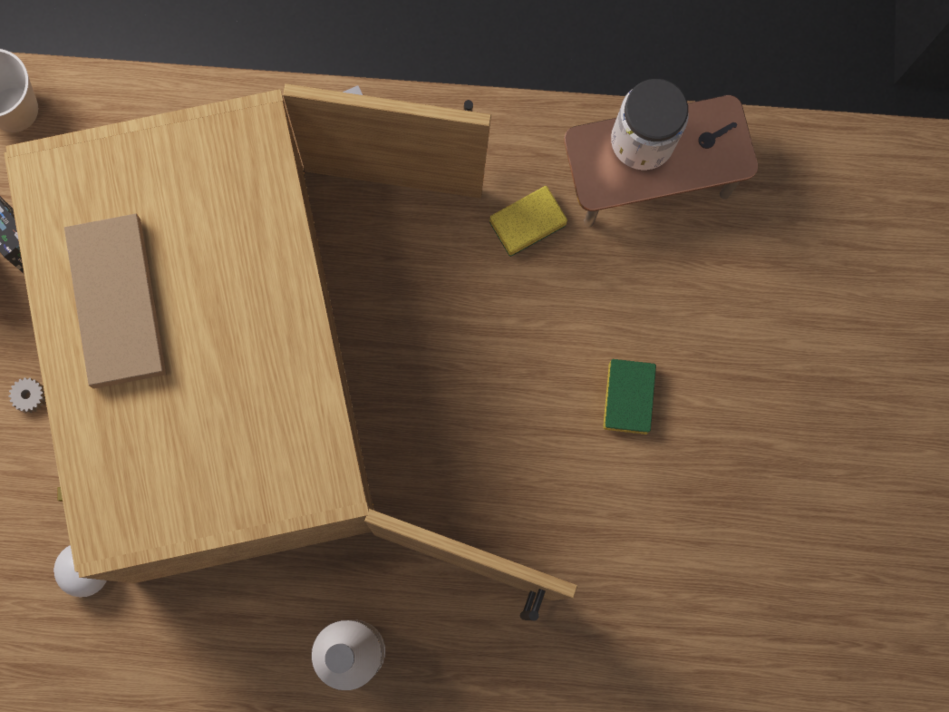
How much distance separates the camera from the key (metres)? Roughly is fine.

1.8m.

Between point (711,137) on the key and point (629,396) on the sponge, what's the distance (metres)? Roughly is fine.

0.3m.

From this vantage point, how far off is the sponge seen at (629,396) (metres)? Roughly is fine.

1.8m.

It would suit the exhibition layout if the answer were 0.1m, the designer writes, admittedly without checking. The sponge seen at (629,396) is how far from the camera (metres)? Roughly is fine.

1.8m.

